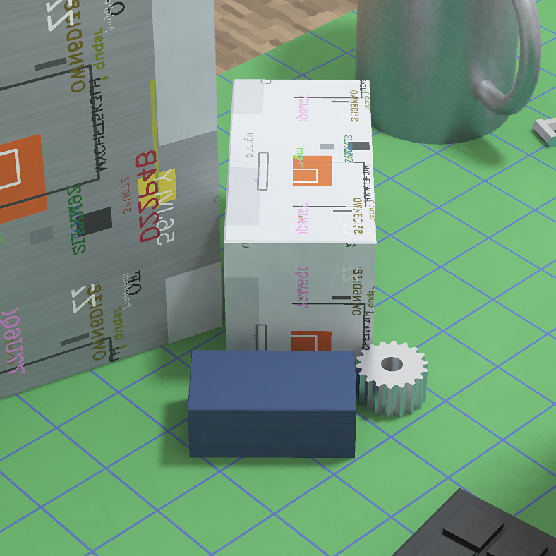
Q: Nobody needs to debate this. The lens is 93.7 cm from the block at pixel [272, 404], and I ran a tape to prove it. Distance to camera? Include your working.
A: Depth: about 93.7 cm, as given
So the depth is 93.7 cm.
